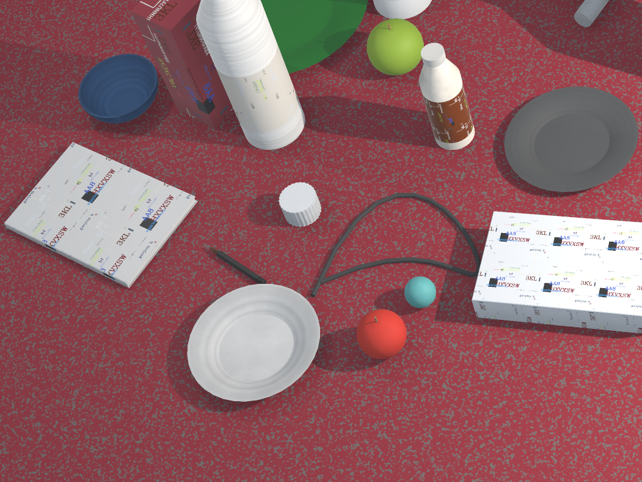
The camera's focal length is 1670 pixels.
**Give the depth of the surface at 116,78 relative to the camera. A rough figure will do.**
2.4 meters

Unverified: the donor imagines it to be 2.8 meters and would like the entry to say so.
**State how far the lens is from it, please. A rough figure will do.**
2.4 meters

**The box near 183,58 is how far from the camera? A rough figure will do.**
2.2 meters

